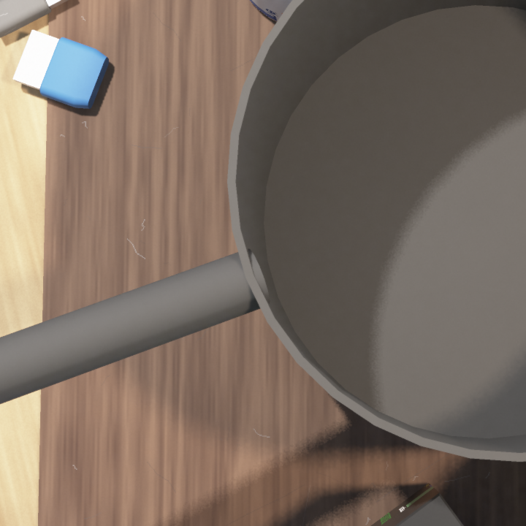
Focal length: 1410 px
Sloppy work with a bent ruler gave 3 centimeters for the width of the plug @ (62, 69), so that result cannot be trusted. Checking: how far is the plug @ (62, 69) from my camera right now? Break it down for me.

Real size ≈ 3.7 cm
Edge pixels: (22, 54), (100, 84)
Size in the image = sqrt((100 - 22)^2 + (84 - 54)^2) = 84 px
Depth = focal length * real size / size in the image = 1410 * 3.7 / 84 = 62.1 cm
